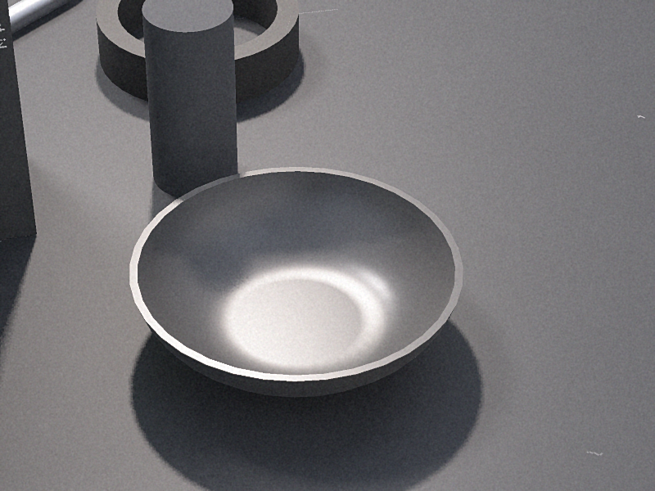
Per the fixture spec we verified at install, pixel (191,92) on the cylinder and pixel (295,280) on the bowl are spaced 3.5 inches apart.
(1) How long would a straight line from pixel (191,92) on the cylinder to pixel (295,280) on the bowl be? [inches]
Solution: 3.5 inches
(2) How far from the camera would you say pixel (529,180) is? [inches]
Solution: 29.1 inches
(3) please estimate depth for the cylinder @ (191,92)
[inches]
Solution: 27.2 inches
